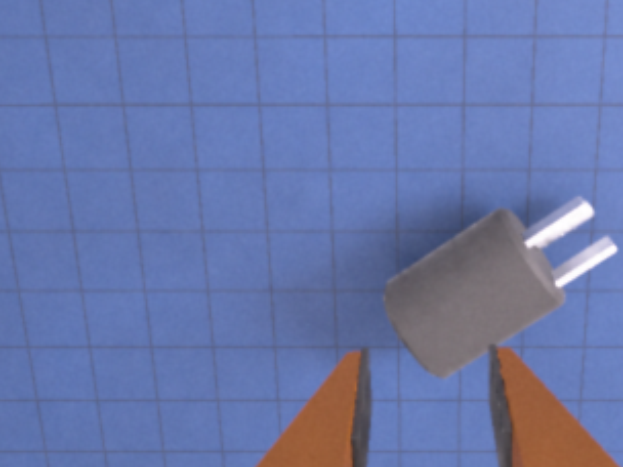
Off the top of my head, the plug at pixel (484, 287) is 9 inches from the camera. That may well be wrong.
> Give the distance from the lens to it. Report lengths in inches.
7.4 inches or so.
